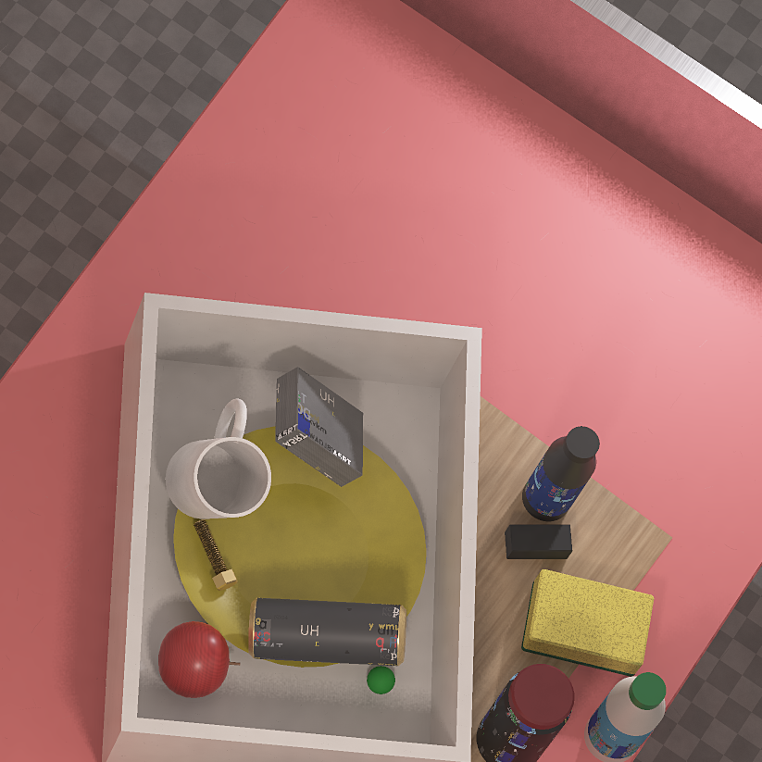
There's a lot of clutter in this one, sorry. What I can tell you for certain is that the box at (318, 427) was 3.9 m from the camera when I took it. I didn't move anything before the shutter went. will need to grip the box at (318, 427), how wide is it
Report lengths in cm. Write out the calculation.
Depth = 390.0 cm (from the question)
Opposite edges: (276, 396), (362, 457)
Apparent span = √((362 - 276)² + (457 - 396)²) = 105 px
Focal length ≈ 4930 px
True span = depth · apparent span / focal length = 390.0 · 105 / 4930 = 8.3 cm
